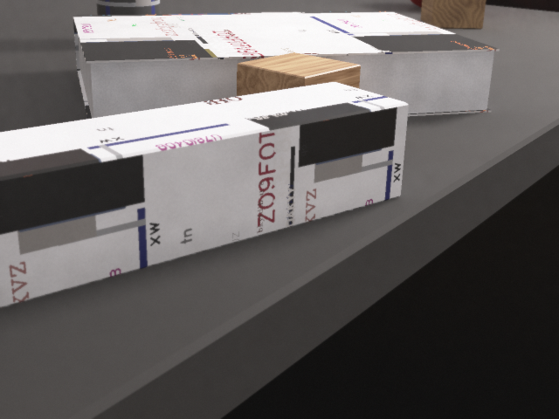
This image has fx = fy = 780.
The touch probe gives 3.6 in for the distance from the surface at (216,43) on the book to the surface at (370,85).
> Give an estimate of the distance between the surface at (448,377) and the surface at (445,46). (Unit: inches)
34.3 in
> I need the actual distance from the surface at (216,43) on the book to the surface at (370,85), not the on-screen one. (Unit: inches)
3.6 in
